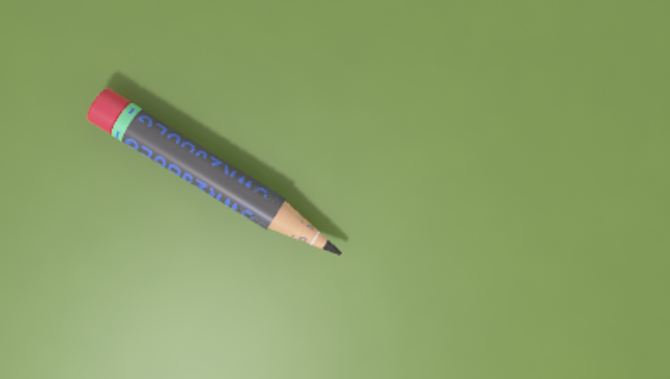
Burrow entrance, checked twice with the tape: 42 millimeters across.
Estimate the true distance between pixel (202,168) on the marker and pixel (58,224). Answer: Approx. 86 millimeters.
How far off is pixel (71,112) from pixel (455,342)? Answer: Approx. 223 millimeters.
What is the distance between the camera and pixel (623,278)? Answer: Approx. 424 millimeters.
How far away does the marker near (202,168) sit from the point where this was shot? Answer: Approx. 409 millimeters.
